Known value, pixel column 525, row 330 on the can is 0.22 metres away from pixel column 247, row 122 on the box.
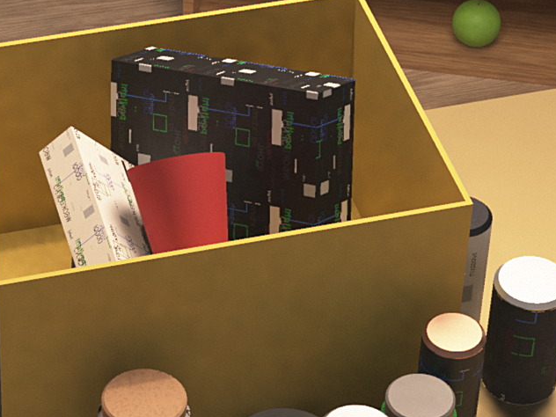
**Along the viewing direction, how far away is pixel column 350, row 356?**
The depth is 1.72 metres.

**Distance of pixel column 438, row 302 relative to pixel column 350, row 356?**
I get 0.07 metres.

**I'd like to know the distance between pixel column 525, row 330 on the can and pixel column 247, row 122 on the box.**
It's 0.22 metres.

